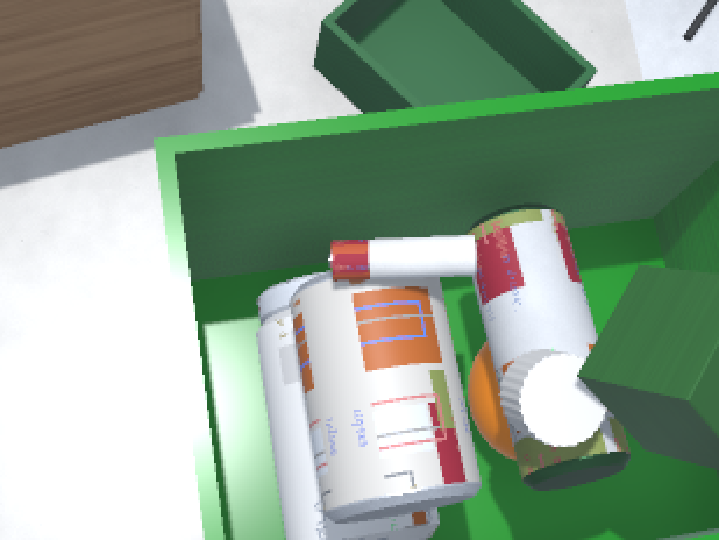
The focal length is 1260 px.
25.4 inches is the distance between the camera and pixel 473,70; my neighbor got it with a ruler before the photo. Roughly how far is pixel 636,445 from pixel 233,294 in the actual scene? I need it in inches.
8.1
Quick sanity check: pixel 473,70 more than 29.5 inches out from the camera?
No.
